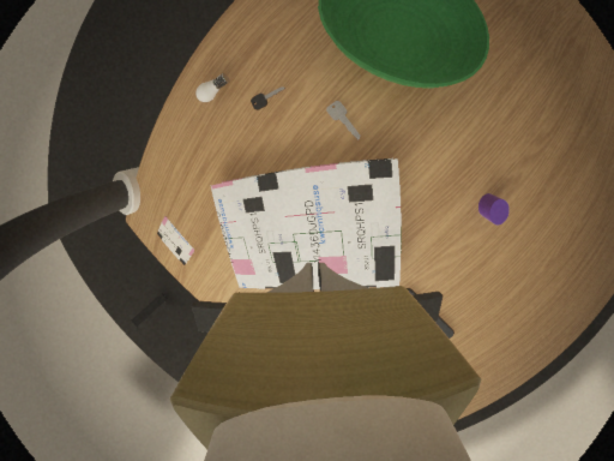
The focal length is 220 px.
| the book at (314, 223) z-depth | 257 mm. |
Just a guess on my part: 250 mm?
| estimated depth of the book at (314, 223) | 257 mm. |
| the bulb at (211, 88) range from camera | 226 mm. |
